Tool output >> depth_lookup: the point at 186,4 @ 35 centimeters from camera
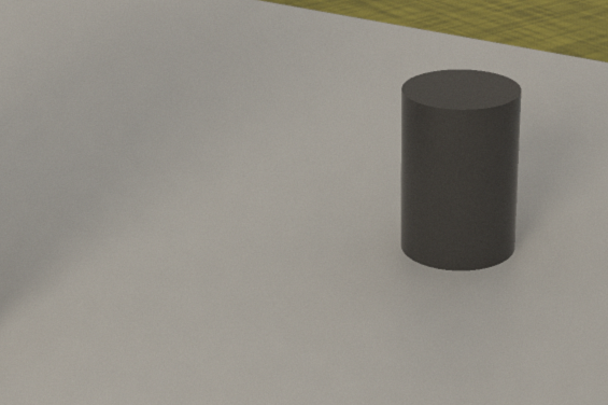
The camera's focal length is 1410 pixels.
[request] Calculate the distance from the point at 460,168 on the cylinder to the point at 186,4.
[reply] Approx. 15.8 centimeters.
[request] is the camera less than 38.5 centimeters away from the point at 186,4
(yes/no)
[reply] Yes.
